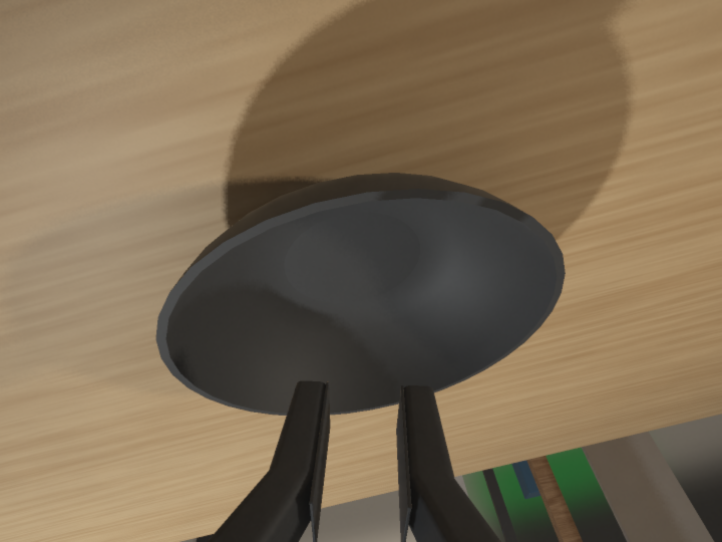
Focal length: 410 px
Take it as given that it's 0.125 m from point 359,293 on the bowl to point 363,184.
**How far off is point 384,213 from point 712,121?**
0.163 m

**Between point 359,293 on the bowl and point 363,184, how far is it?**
0.125 m

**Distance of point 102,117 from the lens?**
0.144 m

